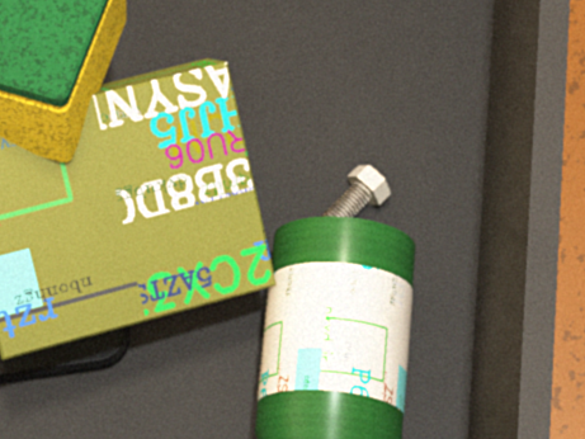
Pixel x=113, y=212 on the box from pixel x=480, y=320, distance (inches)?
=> around 4.8 in
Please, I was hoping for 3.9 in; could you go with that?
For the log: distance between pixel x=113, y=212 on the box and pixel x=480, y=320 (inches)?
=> around 4.8 in
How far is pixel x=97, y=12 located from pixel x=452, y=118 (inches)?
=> around 6 in
